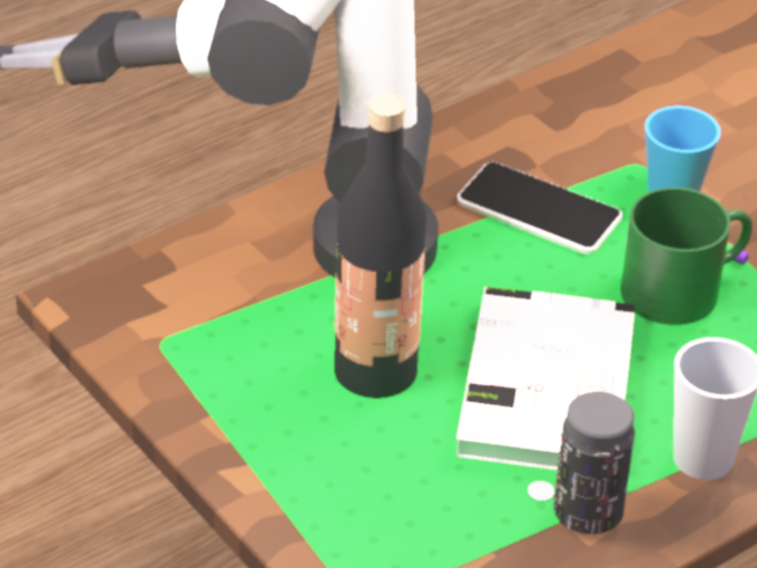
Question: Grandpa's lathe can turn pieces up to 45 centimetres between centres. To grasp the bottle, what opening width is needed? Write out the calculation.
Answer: Distance ≈ 207.1 cm
Edge pixels: (336, 244), (423, 248)
Apparent size = sqrt((423 - 336)^2 + (248 - 244)^2) = 87 px
Focal length ≈ 2430 px
Real size = distance * apparent size / focal length = 207.1 * 87 / 2430 = 7.4 cm
